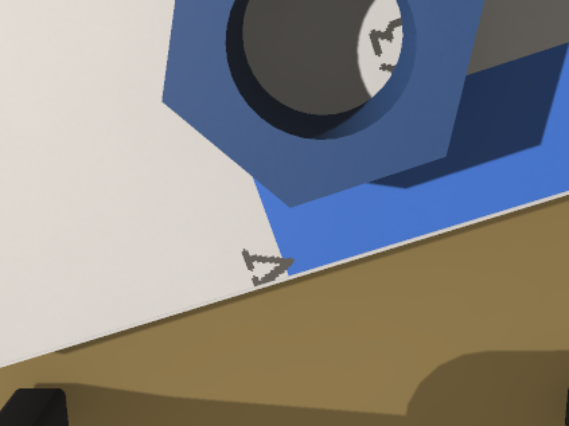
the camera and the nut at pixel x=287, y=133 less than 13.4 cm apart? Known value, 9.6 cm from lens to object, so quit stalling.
Yes
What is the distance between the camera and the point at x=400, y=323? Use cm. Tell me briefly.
The camera is separated from the point at x=400, y=323 by 15.3 cm.
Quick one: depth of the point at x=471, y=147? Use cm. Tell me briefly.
The z-distance from the camera to the point at x=471, y=147 is 11.4 cm.
